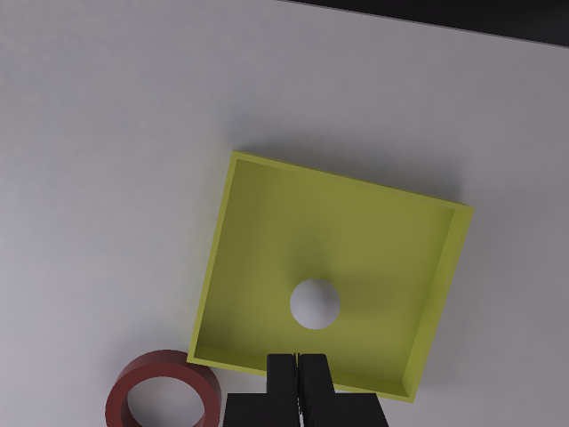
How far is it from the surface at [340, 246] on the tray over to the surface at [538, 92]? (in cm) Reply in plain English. The Euclidean distance from the surface at [340, 246] on the tray to the surface at [538, 92] measures 22.3 centimetres.
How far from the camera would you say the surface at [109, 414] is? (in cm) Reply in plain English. The surface at [109, 414] sits 42.9 centimetres from the camera.
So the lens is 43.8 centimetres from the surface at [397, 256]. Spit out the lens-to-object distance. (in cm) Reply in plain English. The range from the camera to the surface at [397, 256] is 43.8 centimetres.
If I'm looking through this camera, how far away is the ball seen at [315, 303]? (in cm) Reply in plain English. The camera sees the ball seen at [315, 303] at a depth of 39.6 centimetres.
